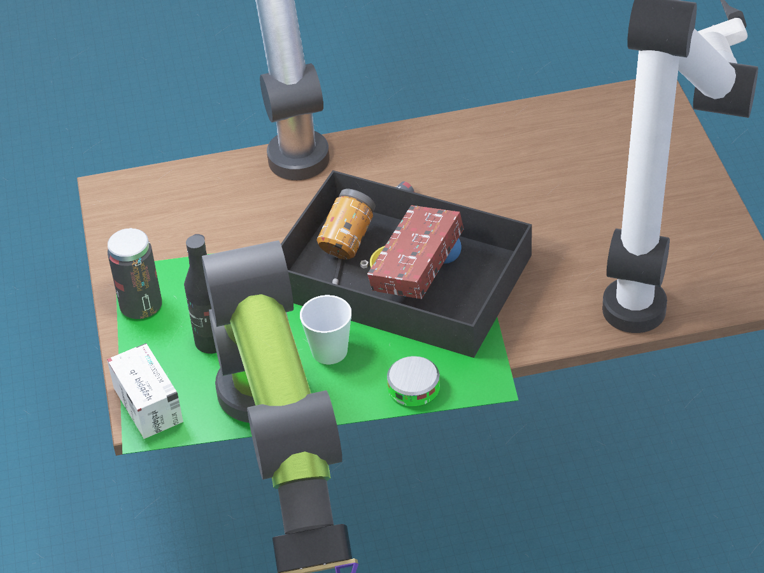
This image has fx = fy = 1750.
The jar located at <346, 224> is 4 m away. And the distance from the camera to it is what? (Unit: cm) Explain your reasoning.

Distance from the camera = 400.0 cm (as stated)
No estimate is needed, so the answer is 400.0 cm.
